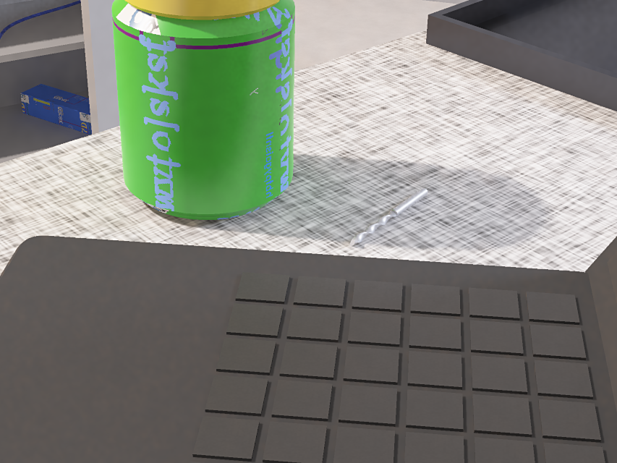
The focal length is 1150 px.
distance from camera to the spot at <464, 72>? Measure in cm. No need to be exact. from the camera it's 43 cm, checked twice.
43 cm
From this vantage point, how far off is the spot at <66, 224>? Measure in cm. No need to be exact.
around 33 cm
